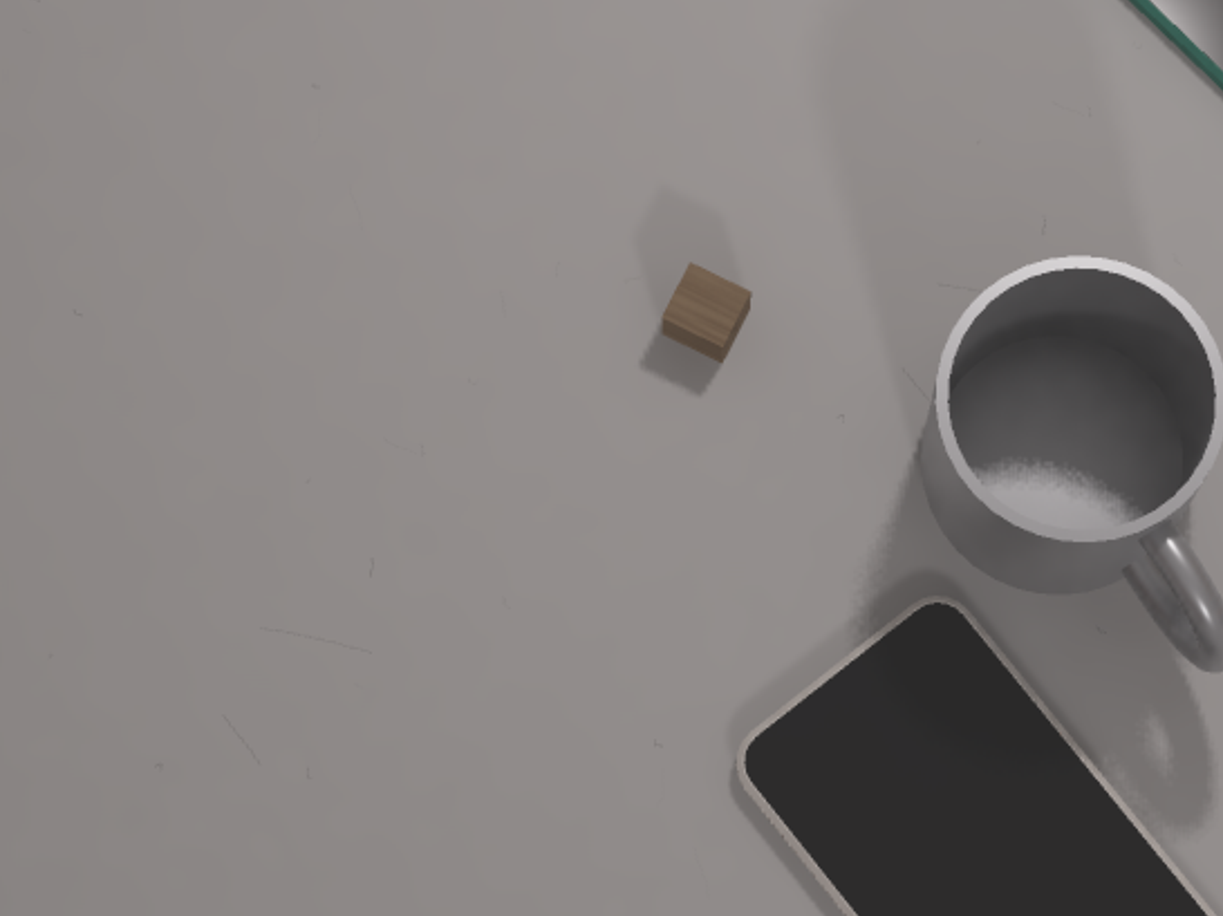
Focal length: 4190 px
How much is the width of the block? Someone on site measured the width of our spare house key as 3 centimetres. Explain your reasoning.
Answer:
Distance from the camera ≈ 108.5 cm
Opposite edges: (672, 295), (738, 328)
Apparent size = √((738 - 672)² + (328 - 295)²) = 74 px
Real size = distance from the camera · apparent size / focal length = 108.5 · 74 / 4190 = 1.9 cm
